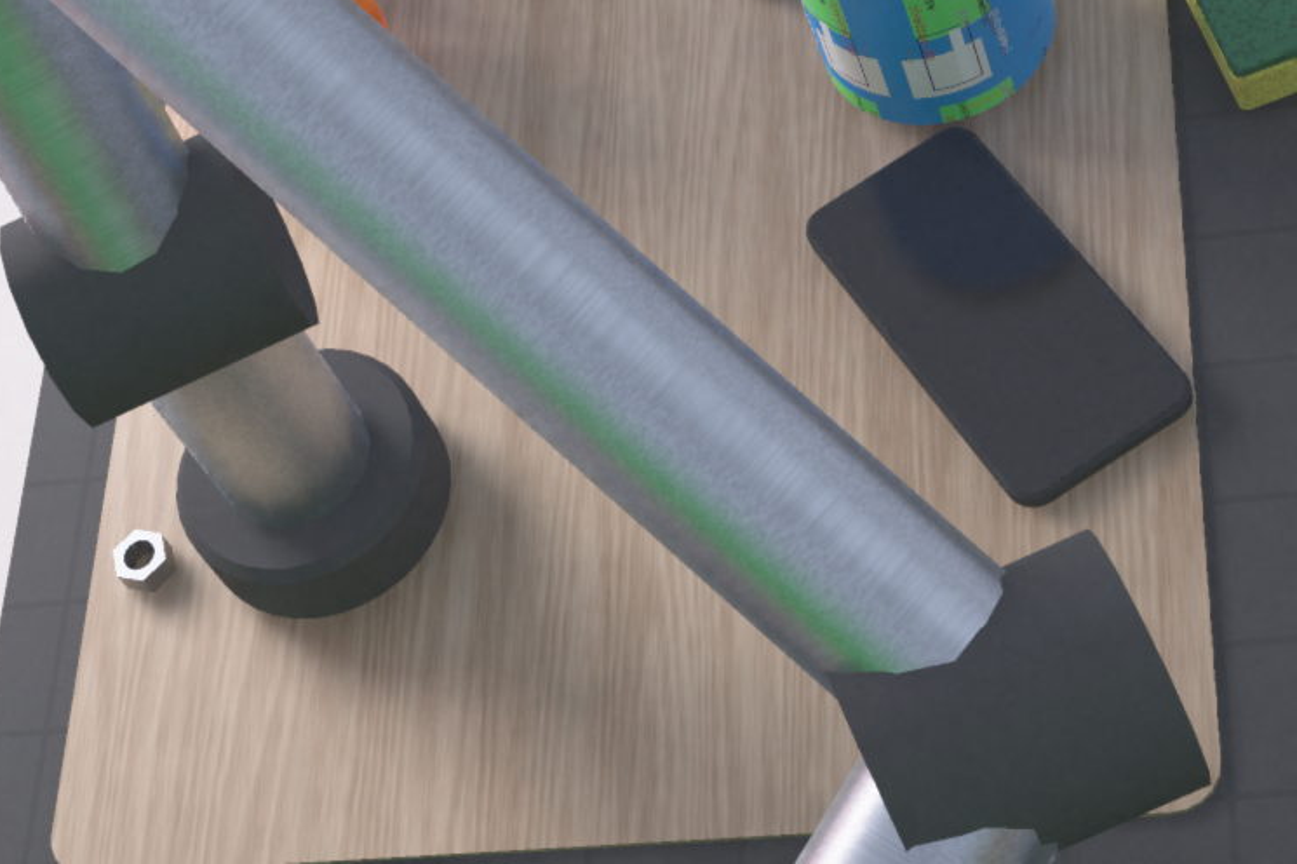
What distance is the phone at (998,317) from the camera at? Around 40.8 inches.
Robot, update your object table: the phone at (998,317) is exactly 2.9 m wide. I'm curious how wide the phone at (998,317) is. 2.9 m can't be right. It looks like about 2.9 inches.
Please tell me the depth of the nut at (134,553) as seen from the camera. 43.4 inches.
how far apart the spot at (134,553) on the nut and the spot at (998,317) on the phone It's about 12.8 inches.
